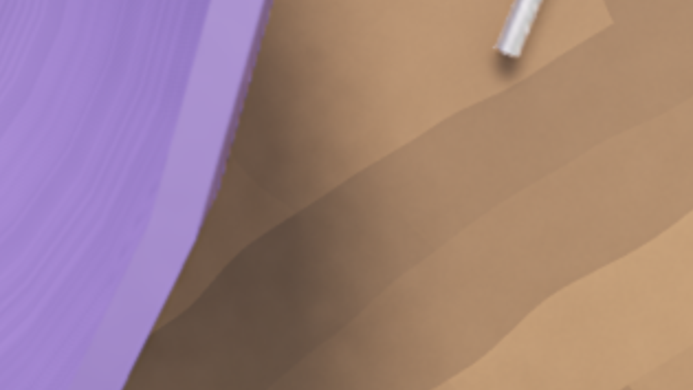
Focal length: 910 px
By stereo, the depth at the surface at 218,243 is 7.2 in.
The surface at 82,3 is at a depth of 6.4 in.
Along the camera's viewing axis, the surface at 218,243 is 7.2 in out.
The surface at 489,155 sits 6.8 in from the camera.
